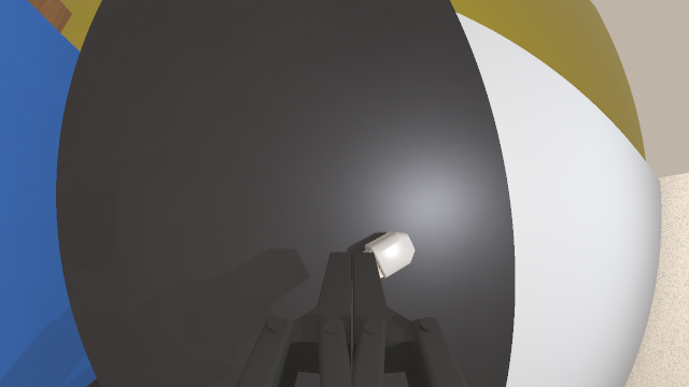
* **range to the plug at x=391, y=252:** 12.8 cm
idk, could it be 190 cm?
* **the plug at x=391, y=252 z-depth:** 12.8 cm
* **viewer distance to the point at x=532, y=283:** 16.8 cm
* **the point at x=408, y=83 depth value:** 15.9 cm
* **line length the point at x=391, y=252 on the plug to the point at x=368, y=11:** 17.3 cm
